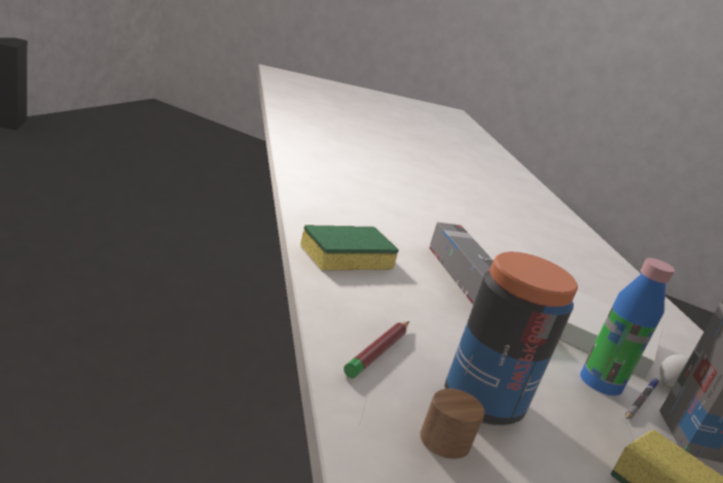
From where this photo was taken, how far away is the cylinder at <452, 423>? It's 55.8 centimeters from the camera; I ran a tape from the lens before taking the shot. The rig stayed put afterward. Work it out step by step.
Depth ≈ 55.8 cm (as stated)
There's nothing to calculate: the depth is 55.8 cm.
